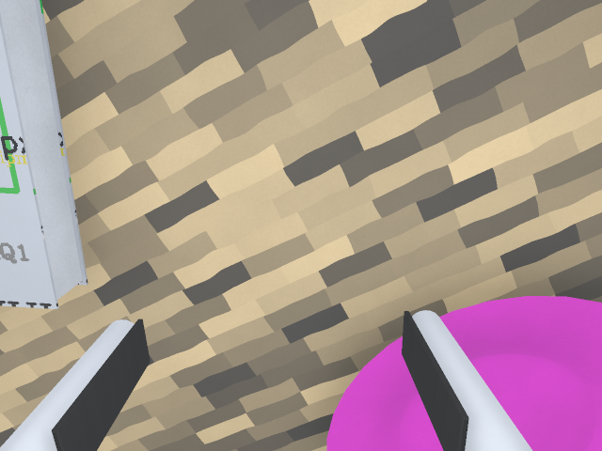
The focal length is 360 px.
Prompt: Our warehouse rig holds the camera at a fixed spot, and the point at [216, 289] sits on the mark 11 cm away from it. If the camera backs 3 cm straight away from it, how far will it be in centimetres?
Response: 14 cm

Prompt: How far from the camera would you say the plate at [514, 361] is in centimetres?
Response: 11.1 cm

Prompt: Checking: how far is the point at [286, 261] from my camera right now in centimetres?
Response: 10.6 cm

